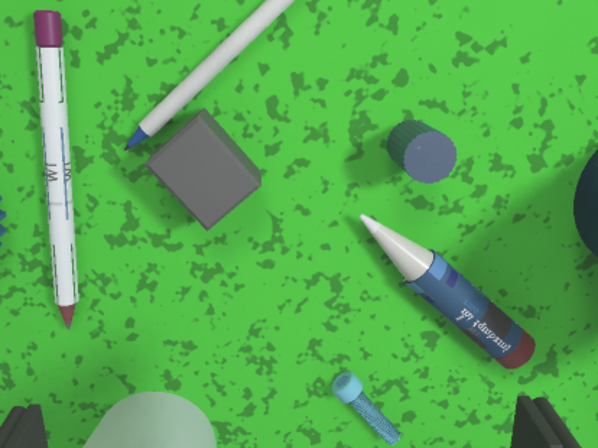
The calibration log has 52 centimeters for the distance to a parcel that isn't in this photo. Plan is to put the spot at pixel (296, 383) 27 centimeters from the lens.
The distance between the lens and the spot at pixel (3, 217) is 24 centimeters.
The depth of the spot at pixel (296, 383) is 28 centimeters.
